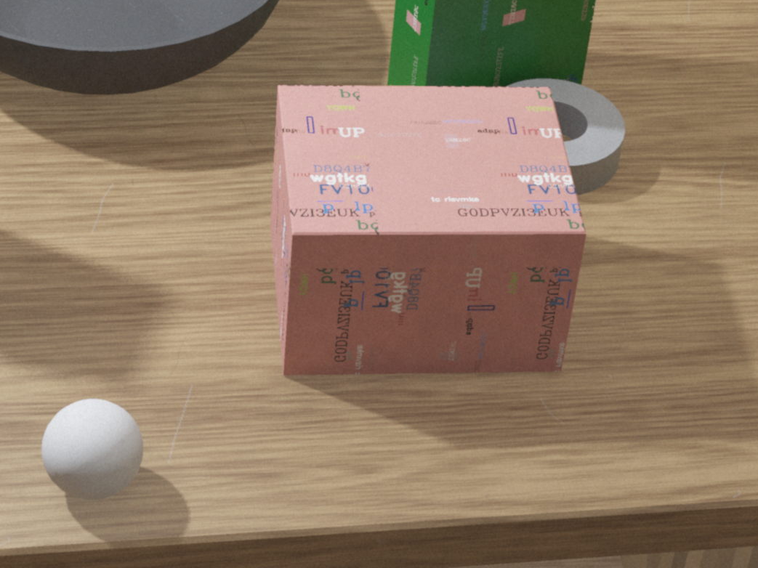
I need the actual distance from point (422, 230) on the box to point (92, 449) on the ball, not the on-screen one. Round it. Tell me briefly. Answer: My estimate is 16 cm.
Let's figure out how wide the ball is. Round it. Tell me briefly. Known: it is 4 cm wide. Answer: 4 cm wide.
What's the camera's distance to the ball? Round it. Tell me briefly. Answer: 86 cm.
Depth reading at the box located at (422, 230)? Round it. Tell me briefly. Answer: Depth: 90 cm.
